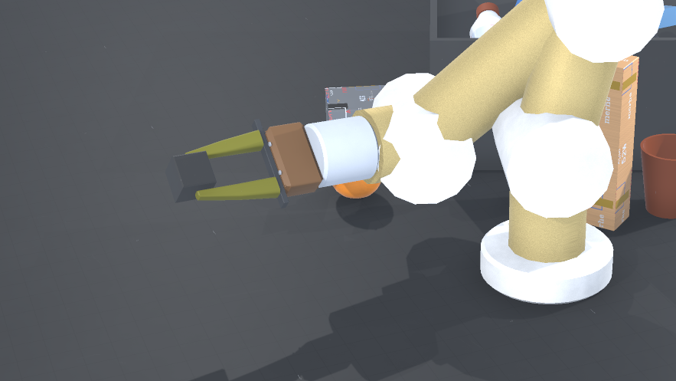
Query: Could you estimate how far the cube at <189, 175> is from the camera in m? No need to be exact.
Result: 1.5 metres
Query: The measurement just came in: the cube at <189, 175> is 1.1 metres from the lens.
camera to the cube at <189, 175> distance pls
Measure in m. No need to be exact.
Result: 1.1 metres
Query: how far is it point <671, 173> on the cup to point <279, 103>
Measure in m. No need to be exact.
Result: 0.4 metres
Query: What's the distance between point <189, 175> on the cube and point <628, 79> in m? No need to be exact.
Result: 0.4 metres
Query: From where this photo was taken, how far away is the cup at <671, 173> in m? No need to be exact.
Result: 1.2 metres
